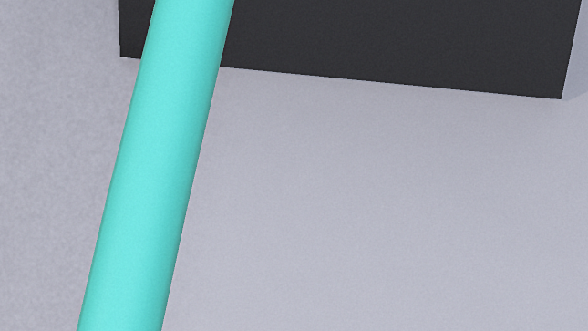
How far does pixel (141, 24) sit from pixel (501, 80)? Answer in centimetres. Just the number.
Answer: 9.4
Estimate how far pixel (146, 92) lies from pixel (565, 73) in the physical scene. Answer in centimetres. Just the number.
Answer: 32.8
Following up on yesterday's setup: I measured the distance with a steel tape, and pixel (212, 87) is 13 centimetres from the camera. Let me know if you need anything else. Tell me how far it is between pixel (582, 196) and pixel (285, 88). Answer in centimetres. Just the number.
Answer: 8.4
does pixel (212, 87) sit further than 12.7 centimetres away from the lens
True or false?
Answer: true
